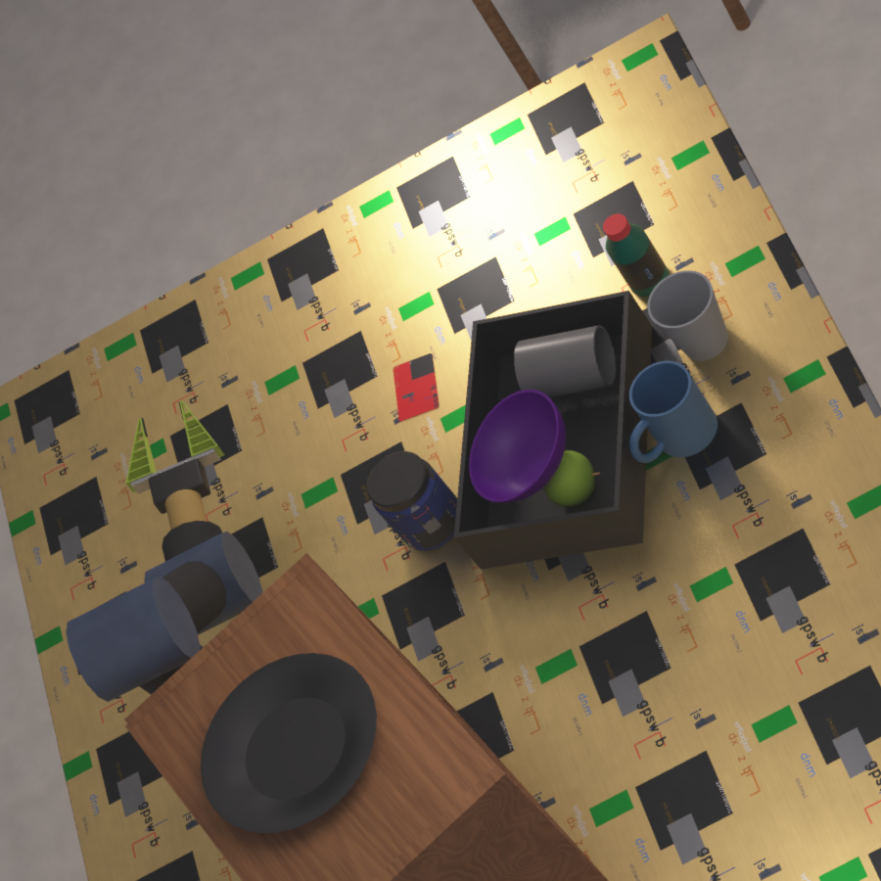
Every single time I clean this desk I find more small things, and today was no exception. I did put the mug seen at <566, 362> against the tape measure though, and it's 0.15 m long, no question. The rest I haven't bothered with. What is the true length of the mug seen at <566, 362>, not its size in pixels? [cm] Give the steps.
True size ≈ 15.0 cm, as given
Answer: 15.0 cm
